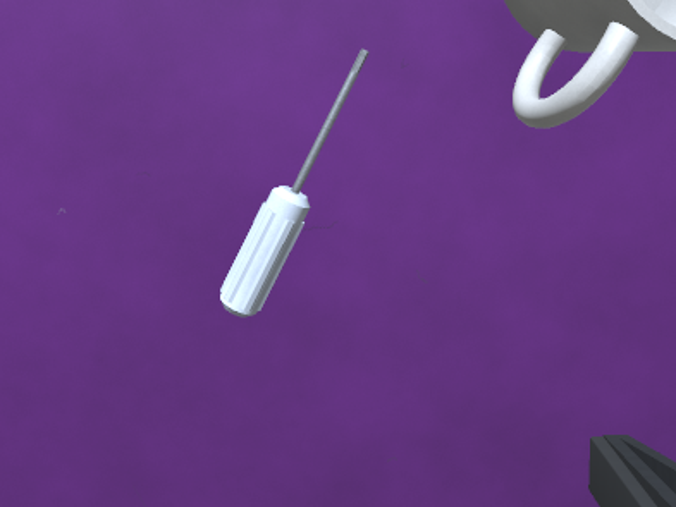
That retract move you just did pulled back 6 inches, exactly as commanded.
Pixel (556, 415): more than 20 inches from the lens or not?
no
